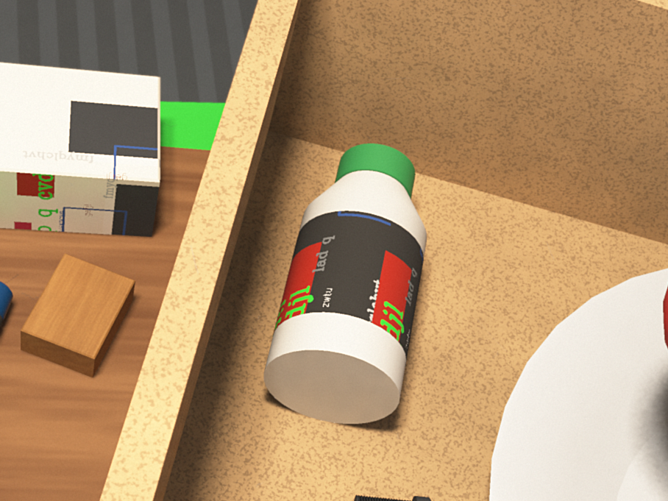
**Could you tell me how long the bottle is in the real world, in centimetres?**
approximately 10.7 cm

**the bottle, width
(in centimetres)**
approximately 4.6 cm

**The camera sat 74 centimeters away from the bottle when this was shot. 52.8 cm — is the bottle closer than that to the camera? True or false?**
false

